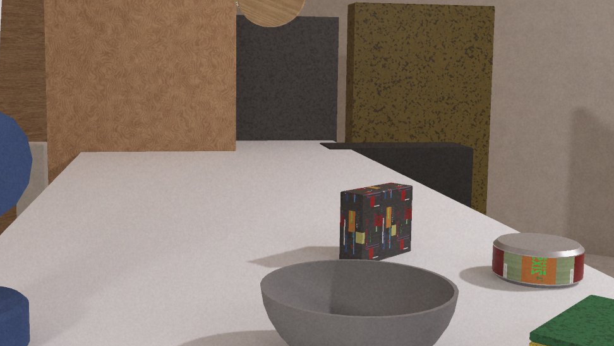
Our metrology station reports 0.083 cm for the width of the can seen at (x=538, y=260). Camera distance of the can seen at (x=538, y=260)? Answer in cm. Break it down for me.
0.083 cm can't be right, so I'll go by the picture.
True size ≈ 8.3 cm
Endpoints: (492, 257), (584, 263)
Size in pixels = sqrt((584 - 492)^2 + (263 - 257)^2) = 92 px
Focal length ≈ 750 px
Depth = focal length * true size / size in pixels = 750 * 8.3 / 92 = 67.7 cm
